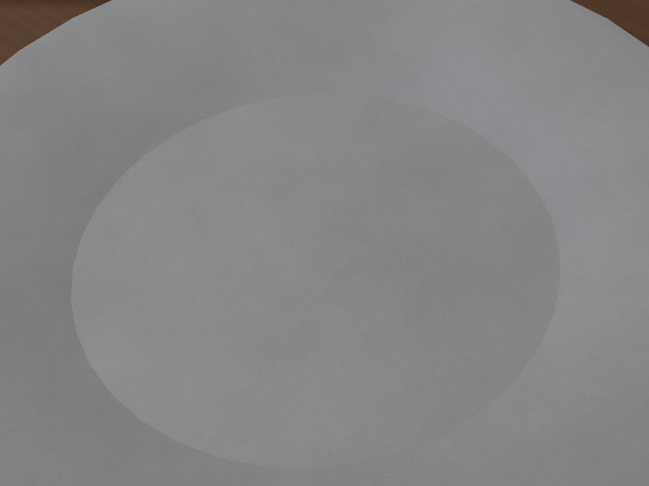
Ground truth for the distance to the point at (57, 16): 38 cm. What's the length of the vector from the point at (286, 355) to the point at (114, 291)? approx. 4.7 cm
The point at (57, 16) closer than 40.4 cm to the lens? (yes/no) yes
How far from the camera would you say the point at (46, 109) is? approx. 33 cm
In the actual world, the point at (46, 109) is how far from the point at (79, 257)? approx. 4.8 cm
